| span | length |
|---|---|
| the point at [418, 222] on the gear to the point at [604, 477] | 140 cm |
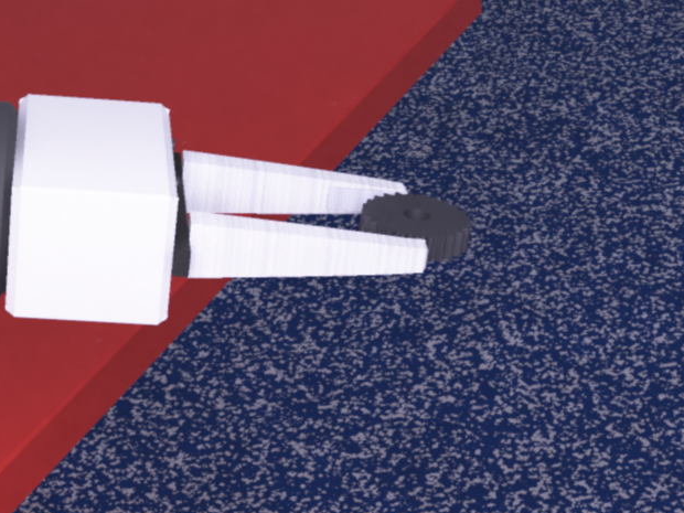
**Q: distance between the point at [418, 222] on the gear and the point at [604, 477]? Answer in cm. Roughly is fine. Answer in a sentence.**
It's 140 cm, as stated.

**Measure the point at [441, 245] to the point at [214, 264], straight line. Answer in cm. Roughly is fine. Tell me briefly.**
8 cm

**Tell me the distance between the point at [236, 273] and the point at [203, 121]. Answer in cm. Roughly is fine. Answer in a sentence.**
I get 53 cm.

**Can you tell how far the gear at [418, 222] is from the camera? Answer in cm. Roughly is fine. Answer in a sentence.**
That's 72 cm.

